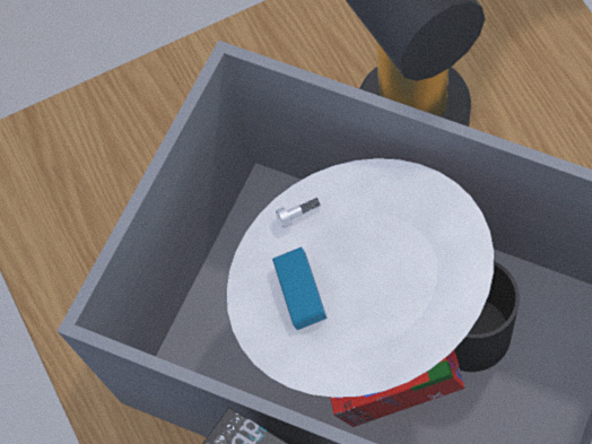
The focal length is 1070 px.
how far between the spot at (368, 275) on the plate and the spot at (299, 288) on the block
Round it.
2 inches
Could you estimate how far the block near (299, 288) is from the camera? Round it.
31 inches
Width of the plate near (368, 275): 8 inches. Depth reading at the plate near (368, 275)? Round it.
31 inches
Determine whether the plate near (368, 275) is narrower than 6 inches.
No
